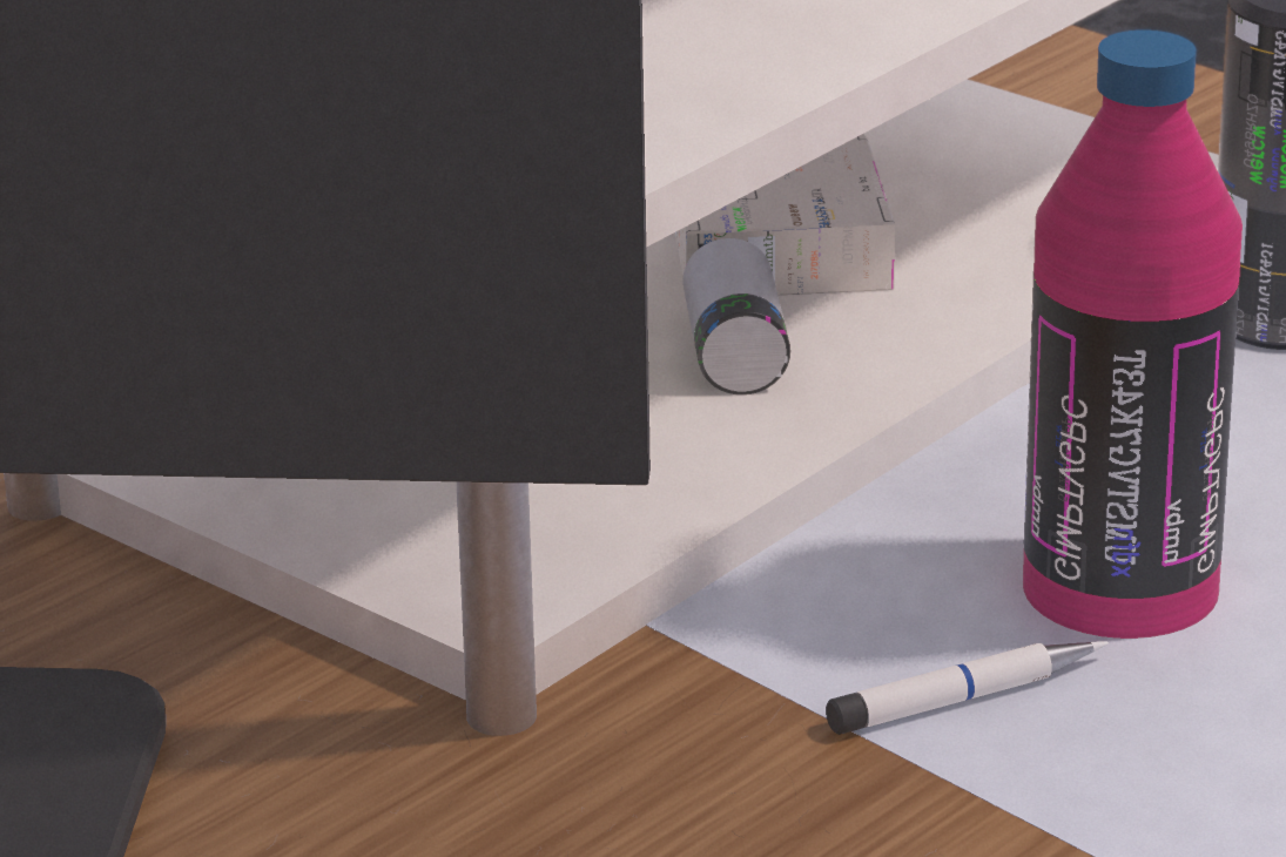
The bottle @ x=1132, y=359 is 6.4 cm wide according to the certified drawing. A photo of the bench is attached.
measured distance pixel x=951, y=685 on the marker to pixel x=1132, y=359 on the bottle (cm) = 11.7
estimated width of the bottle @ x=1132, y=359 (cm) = 6.4
